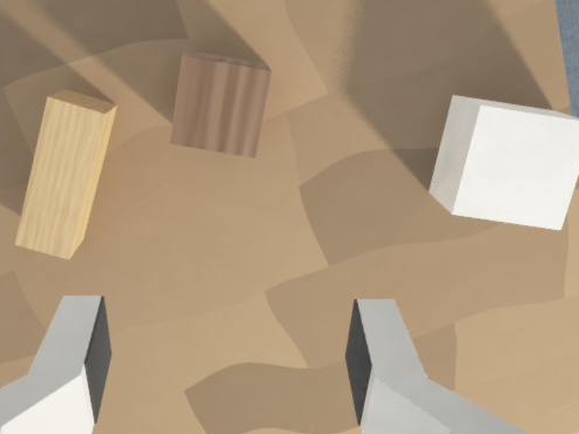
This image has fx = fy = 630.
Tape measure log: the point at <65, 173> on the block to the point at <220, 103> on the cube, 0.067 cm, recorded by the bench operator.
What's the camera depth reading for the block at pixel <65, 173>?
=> 0.237 m
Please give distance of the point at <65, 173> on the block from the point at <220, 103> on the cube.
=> I think there's been a mix-up: it looks like 0.067 m, not 0.067 cm.
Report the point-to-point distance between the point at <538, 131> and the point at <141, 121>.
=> 0.155 m
